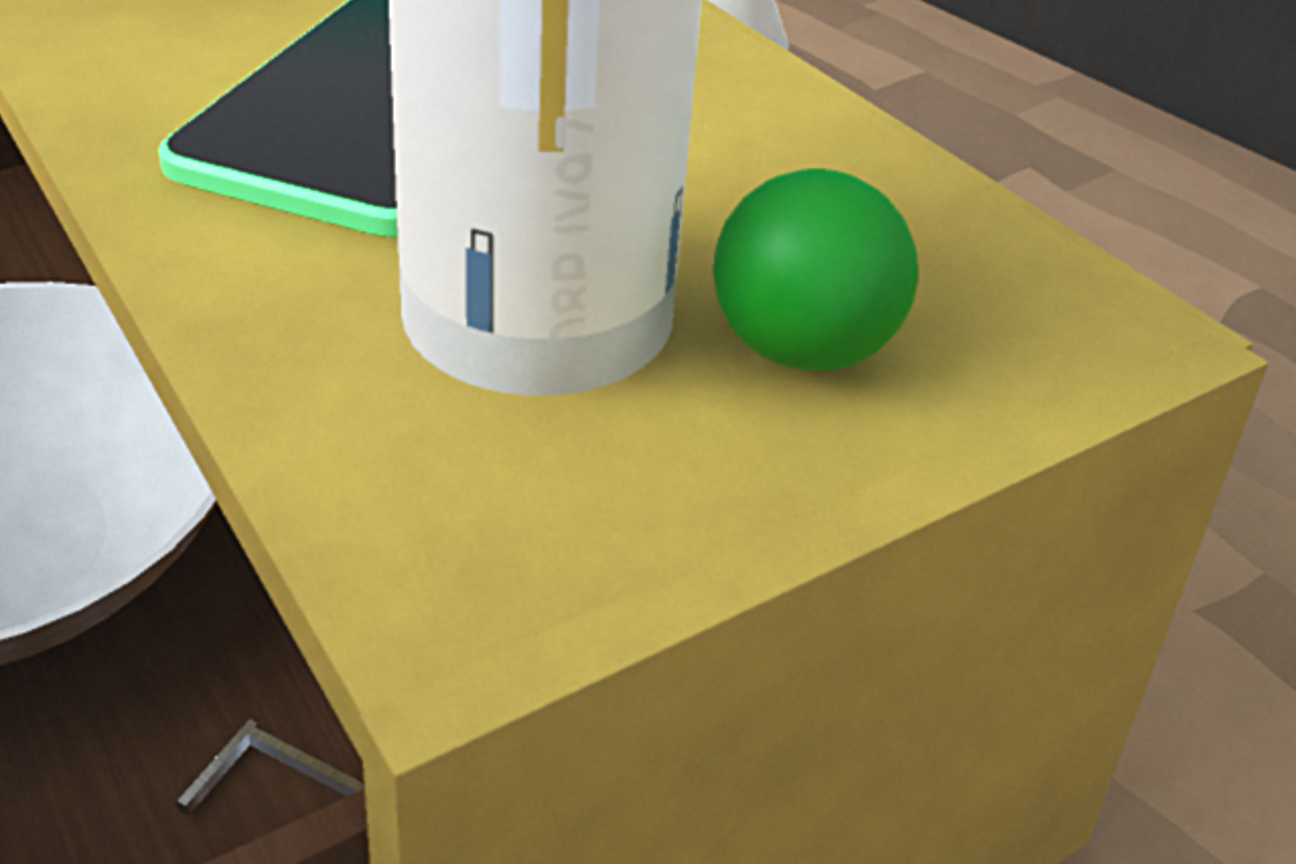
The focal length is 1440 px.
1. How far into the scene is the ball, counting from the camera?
28.5 centimetres
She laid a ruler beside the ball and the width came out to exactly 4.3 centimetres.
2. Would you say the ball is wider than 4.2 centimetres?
Yes
